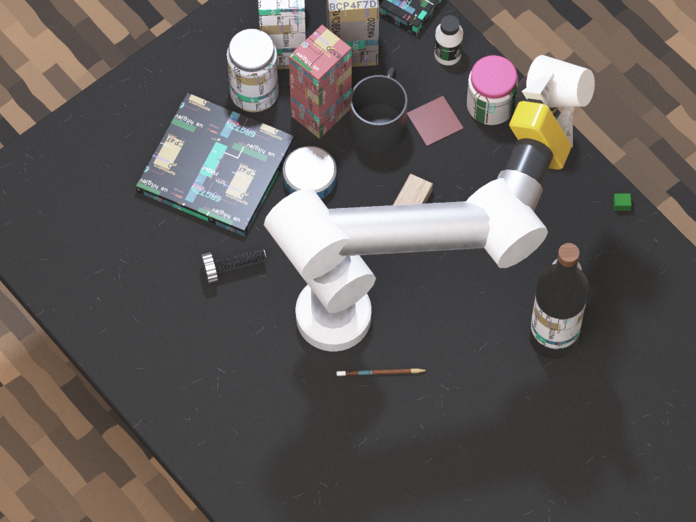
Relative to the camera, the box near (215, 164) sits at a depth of 4.08 m.
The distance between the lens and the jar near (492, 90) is 4.04 m.
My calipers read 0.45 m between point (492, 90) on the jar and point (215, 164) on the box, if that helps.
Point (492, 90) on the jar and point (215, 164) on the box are 0.45 m apart.
